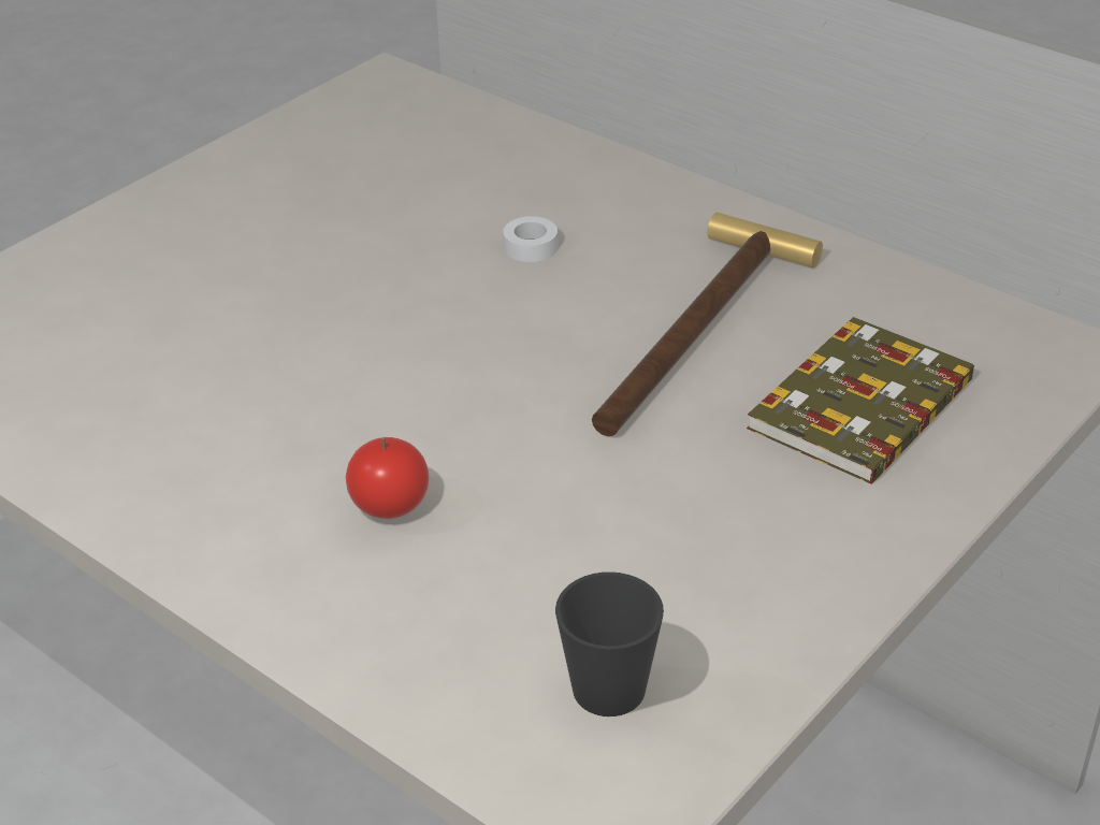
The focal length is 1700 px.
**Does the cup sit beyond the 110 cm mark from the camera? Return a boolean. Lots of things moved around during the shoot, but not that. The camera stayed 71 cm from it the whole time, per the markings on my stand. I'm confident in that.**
False

